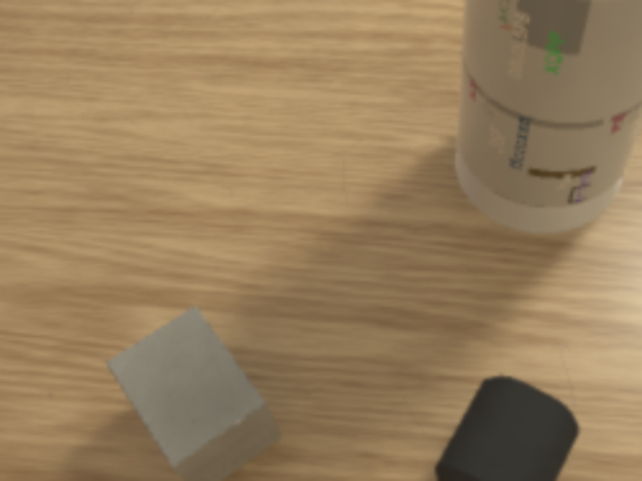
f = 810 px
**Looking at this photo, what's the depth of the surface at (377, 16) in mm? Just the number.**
320

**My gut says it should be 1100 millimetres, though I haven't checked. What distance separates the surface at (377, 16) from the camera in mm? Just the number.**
320

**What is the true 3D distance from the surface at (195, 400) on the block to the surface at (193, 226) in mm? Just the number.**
79

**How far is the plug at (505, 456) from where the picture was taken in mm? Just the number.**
197

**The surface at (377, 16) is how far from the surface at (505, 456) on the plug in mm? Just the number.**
189

